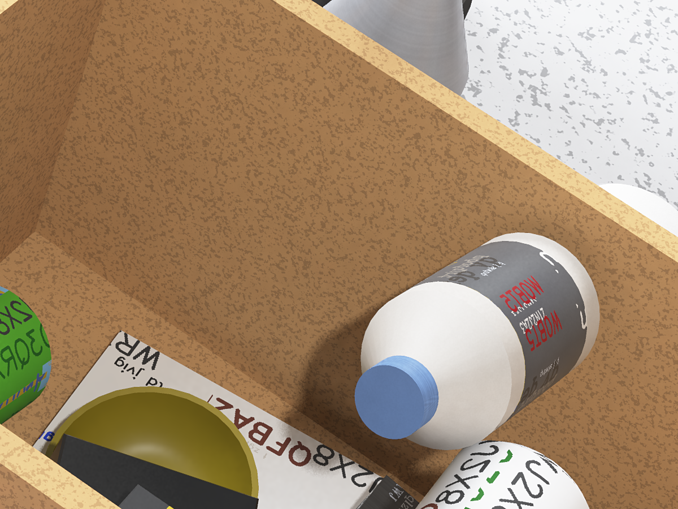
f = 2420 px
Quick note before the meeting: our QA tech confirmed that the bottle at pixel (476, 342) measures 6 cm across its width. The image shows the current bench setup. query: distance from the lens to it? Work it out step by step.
Physical size = 6.0 cm (given)
Edge pixels: (431, 276), (516, 413)
Size in pixels = sqrt((516 - 431)**2 + (413 - 276)**2) = 161 px
Distance = focal length * physical size / size in pixels = 2420 * 6.0 / 161 = 90.2 cm
